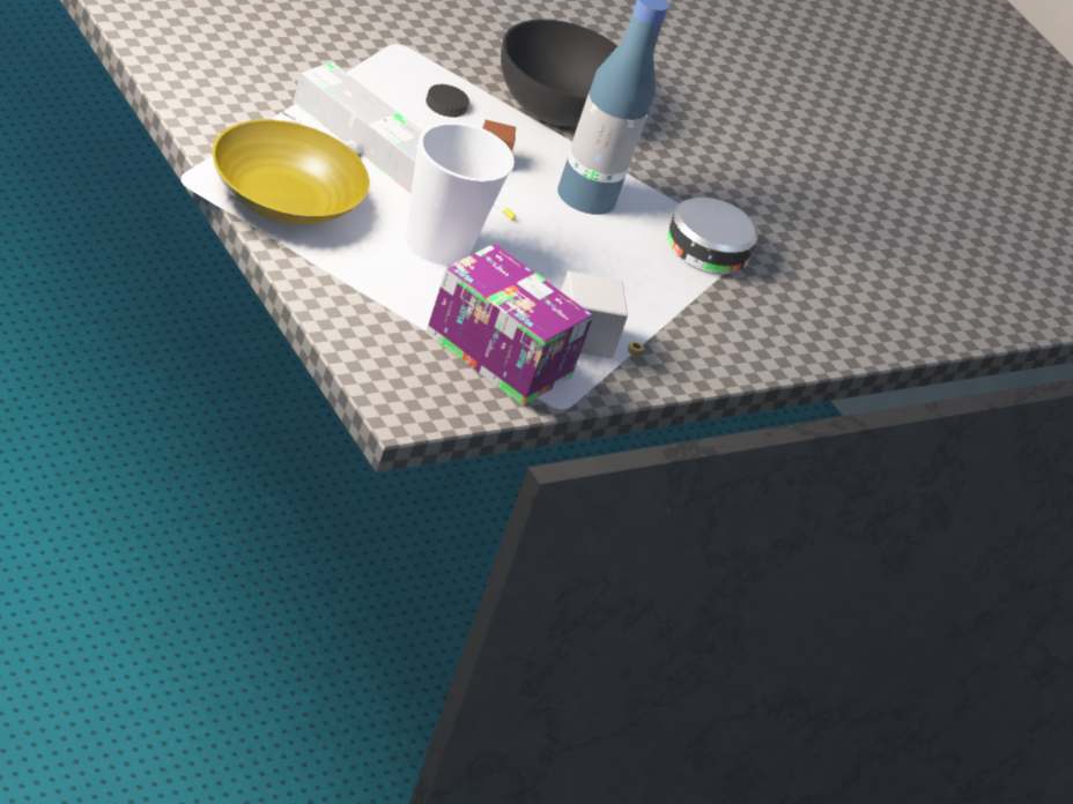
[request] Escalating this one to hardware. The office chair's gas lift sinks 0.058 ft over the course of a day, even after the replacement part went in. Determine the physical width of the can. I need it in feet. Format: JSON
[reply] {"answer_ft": 0.3}
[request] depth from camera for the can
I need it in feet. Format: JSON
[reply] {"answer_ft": 9.6}
